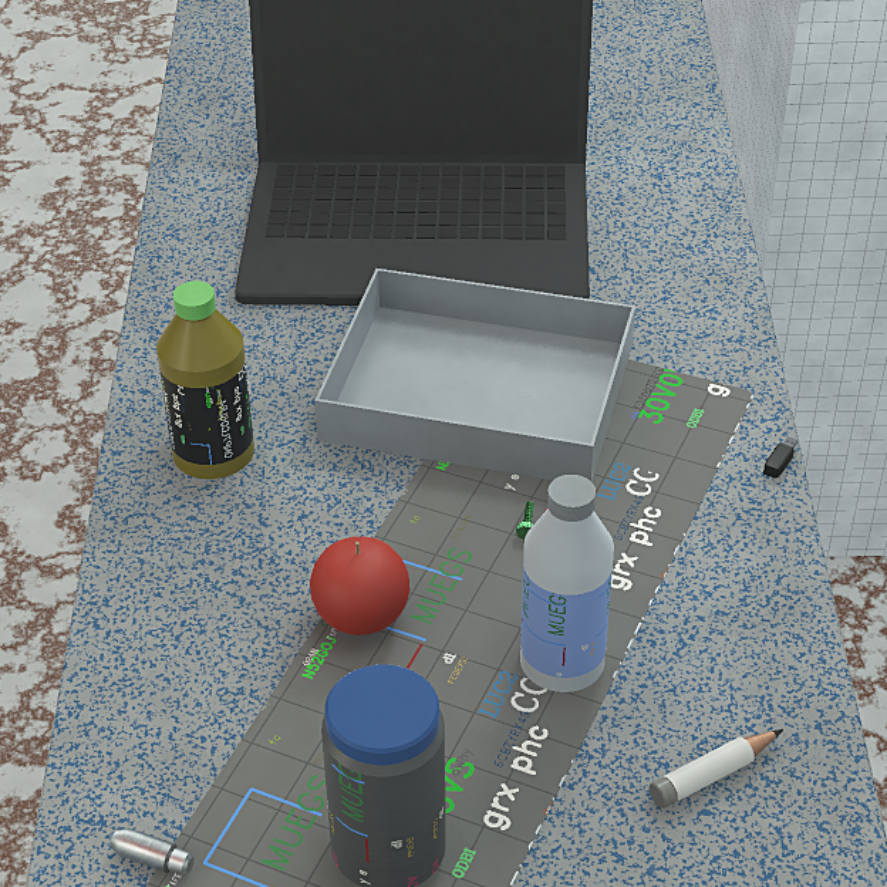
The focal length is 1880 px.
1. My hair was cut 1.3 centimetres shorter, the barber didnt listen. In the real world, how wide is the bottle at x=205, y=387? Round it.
6 centimetres
